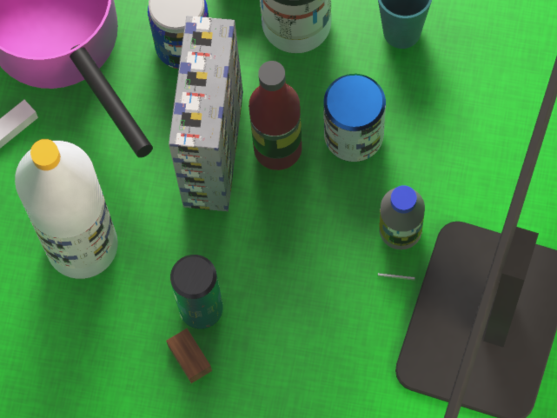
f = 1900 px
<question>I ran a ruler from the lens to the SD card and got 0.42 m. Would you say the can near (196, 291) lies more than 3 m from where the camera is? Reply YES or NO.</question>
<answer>NO.</answer>
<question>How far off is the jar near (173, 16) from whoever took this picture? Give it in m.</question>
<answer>~2.29 m.</answer>
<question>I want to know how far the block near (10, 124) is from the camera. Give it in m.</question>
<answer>~2.36 m.</answer>
